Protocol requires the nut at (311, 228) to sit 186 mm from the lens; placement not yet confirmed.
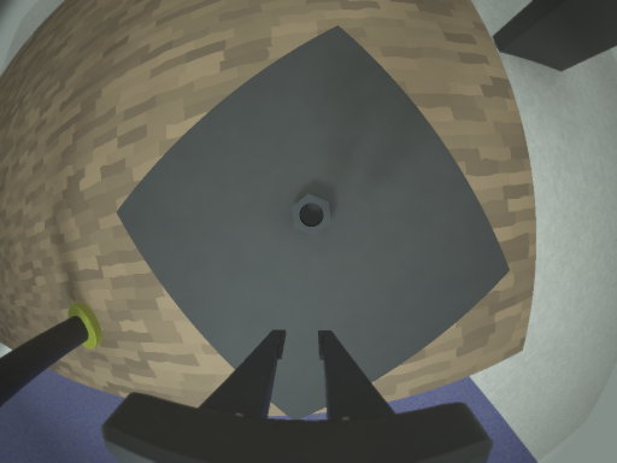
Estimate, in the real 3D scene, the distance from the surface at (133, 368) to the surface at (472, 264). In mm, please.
Approximately 572 mm.
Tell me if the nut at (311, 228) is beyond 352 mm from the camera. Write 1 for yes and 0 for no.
0
